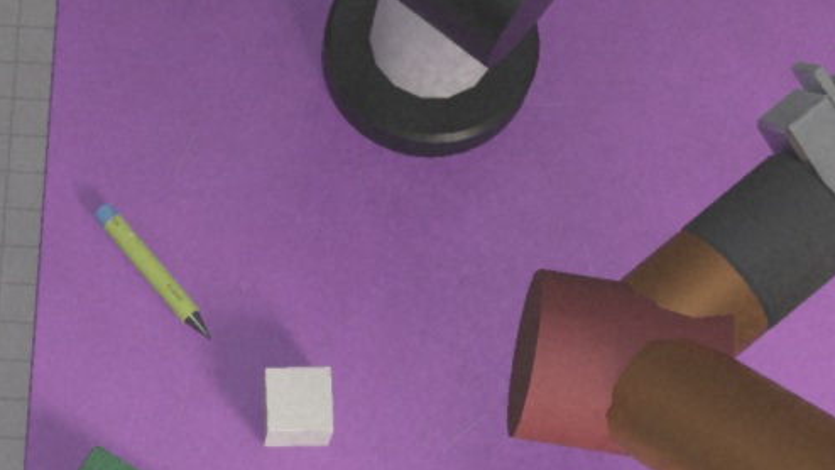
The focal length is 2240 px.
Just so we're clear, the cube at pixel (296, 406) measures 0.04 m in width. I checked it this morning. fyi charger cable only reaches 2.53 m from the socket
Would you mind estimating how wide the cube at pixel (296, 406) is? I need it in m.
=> 0.04 m
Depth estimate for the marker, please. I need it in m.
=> 1.34 m
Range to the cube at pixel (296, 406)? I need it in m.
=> 1.29 m
